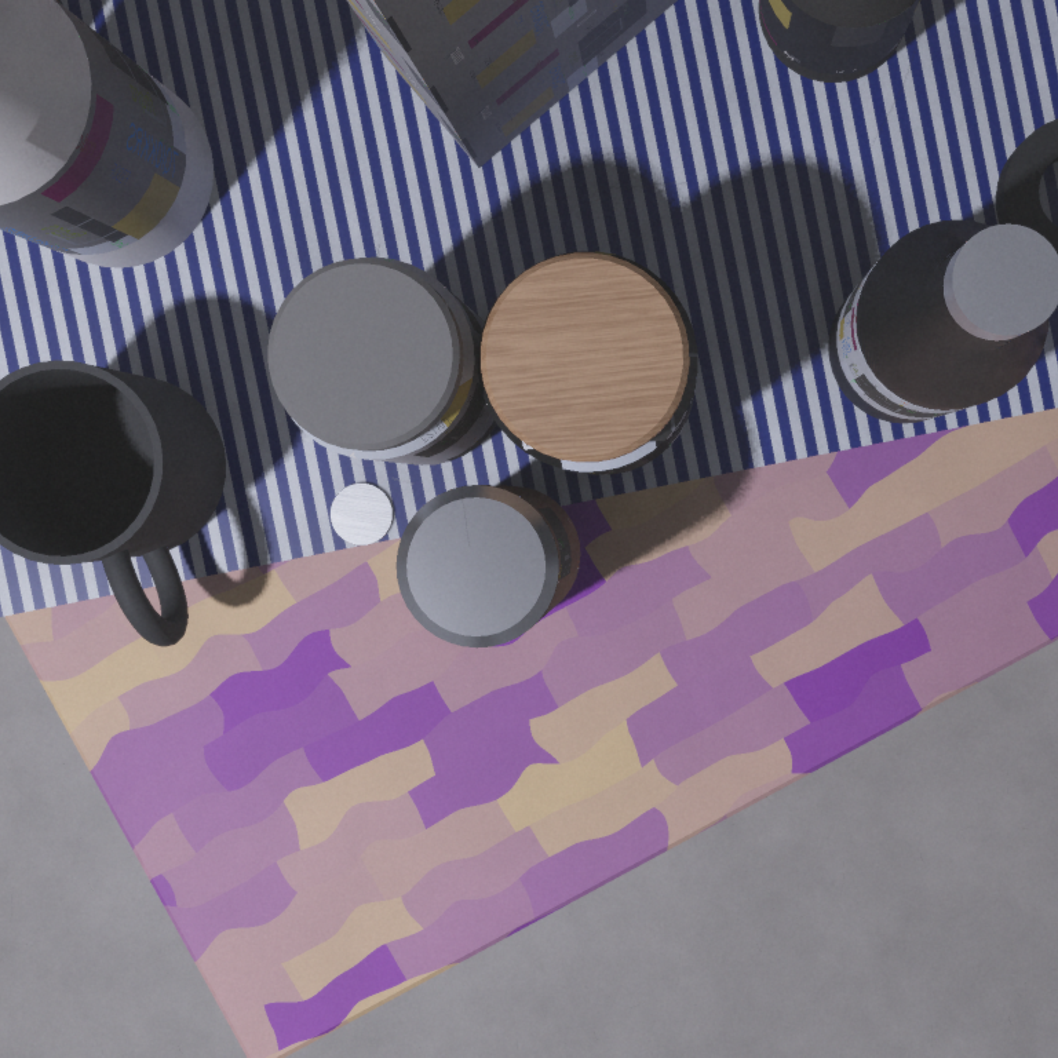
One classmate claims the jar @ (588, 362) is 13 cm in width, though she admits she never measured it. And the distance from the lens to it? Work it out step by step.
Actual size ≈ 7.2 cm
Edges: (480, 343), (696, 379)
Size in pixels = √((696 − 480)² + (379 − 343)²) = 219 px
Focal length ≈ 1840 px
Distance = focal length × actual size / size in pixels = 1840 × 7.2 / 219 = 60.5 cm
